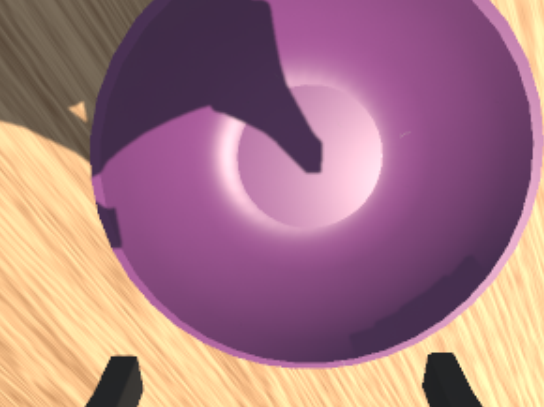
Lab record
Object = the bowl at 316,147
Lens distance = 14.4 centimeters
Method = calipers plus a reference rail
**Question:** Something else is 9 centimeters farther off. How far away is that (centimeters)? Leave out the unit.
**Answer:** 23.4

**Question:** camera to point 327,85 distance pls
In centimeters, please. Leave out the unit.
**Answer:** 13.8

